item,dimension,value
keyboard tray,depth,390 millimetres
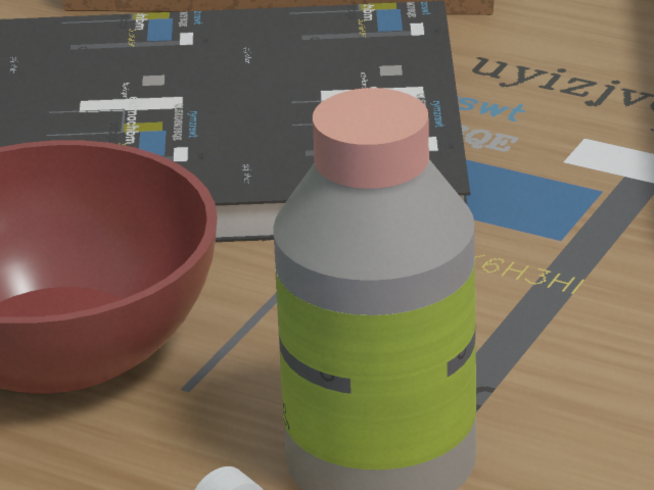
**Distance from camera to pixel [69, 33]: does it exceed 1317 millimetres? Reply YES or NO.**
NO

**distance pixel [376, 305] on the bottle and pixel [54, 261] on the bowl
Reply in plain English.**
Pixel [376, 305] on the bottle and pixel [54, 261] on the bowl are 164 millimetres apart.

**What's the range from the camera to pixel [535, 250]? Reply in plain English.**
Measured from the camera, pixel [535, 250] is 825 millimetres away.

